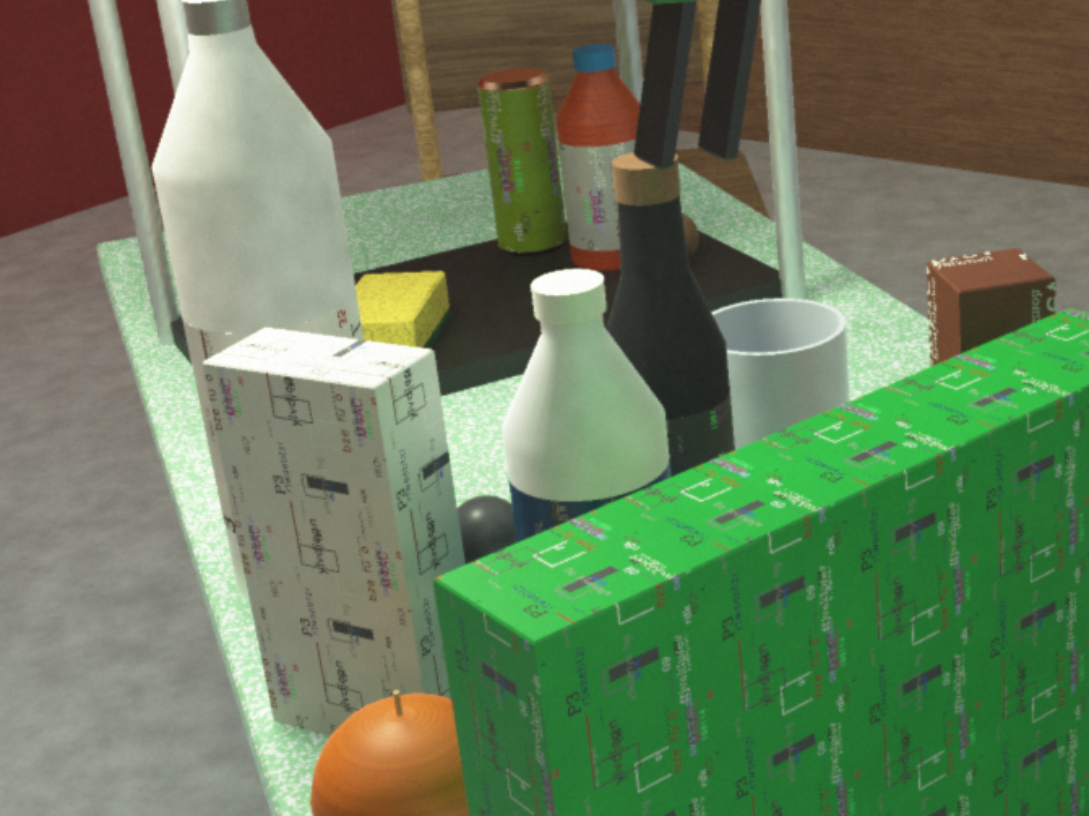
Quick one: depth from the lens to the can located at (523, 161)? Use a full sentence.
Seen from the camera, the can located at (523, 161) lies at a depth of 53.8in.
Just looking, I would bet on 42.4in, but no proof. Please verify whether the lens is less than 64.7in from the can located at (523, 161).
yes
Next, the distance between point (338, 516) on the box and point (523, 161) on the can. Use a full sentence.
Point (338, 516) on the box and point (523, 161) on the can are 24.5in apart.
